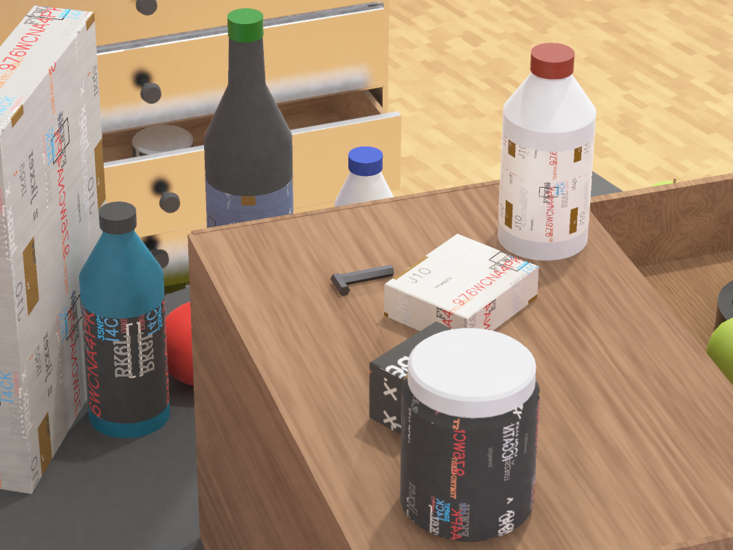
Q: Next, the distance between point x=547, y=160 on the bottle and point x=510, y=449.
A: My estimate is 32 cm.
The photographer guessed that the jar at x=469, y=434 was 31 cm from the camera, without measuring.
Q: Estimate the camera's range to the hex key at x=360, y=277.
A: Maybe 160 cm.
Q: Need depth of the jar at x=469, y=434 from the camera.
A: That's 132 cm.
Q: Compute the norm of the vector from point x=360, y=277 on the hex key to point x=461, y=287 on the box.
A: Roughly 9 cm.
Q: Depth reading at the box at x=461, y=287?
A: The box at x=461, y=287 sits about 155 cm away.
